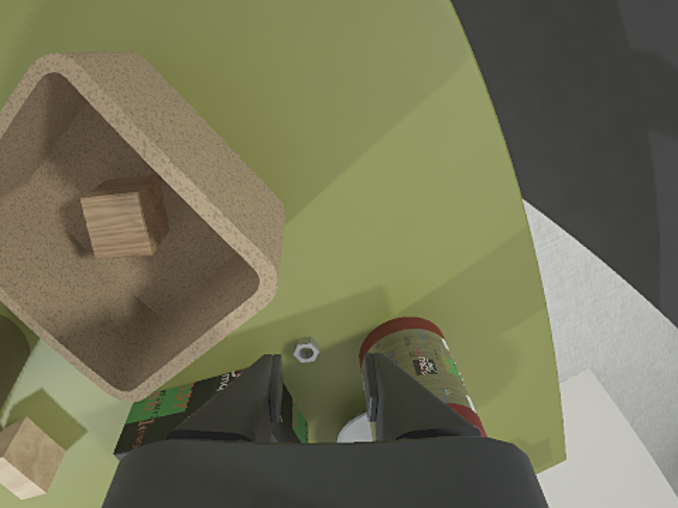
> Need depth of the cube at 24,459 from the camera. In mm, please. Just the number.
295
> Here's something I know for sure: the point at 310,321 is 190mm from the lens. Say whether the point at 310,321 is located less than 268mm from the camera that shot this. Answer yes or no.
yes
